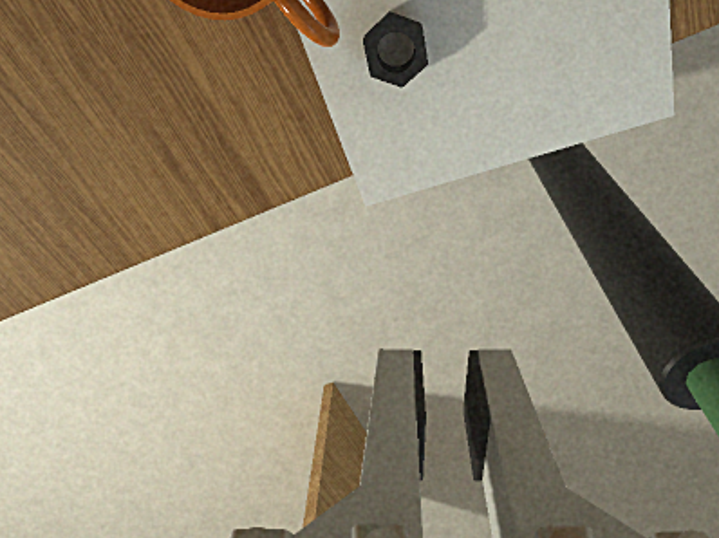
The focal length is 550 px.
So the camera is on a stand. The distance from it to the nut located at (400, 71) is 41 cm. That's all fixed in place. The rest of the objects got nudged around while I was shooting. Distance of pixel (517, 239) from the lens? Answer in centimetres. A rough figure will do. 166
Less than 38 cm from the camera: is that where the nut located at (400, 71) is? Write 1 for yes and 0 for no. 0
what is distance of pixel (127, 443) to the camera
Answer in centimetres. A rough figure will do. 225
